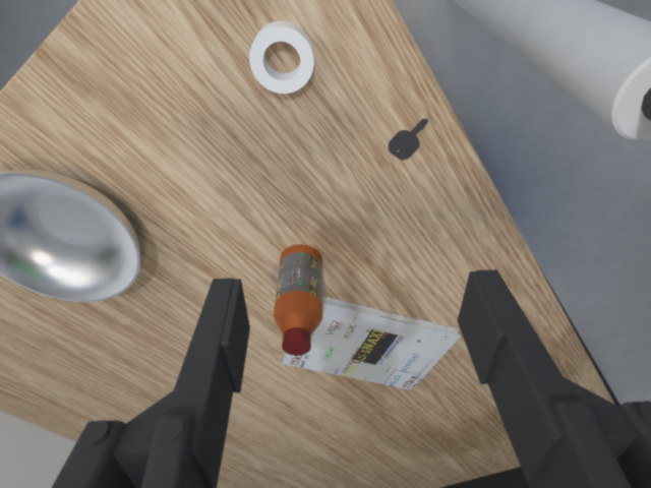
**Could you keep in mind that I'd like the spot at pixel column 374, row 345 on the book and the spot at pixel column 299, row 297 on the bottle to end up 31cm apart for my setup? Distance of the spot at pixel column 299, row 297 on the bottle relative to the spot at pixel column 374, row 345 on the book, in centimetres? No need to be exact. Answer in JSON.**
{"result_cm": 22}

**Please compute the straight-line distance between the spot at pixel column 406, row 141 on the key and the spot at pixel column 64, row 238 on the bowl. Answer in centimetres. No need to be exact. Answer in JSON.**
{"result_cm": 41}

